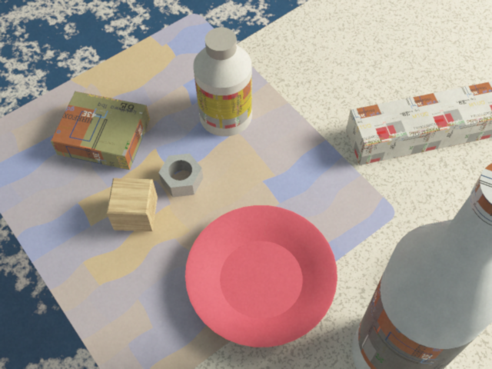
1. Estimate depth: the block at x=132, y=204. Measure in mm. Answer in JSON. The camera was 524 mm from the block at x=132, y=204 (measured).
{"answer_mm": 524}
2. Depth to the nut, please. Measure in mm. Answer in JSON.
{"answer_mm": 572}
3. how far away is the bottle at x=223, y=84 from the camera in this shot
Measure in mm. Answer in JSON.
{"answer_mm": 534}
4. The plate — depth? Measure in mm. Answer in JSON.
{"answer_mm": 523}
